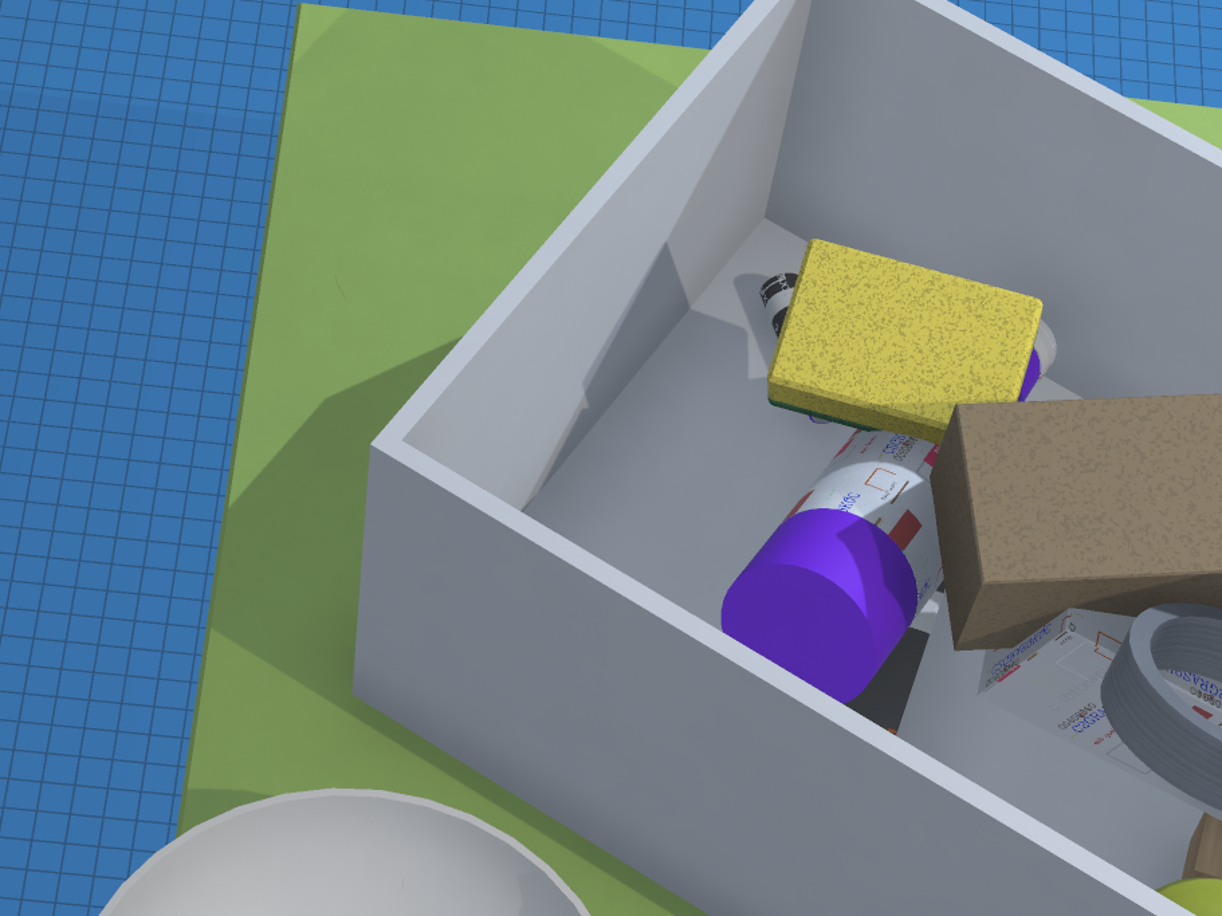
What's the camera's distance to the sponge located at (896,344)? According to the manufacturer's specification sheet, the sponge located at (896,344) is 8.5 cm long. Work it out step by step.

Real size: about 8.5 cm (given)
Endpoints: (785, 319), (1020, 383)
Size in pixels = sqrt((1020 - 785)^2 + (383 - 319)^2) = 244 px
Focal length: about 3490 px
Depth = focal length * real size / size in pixels = 3490 * 8.5 / 244 = 121.6 cm
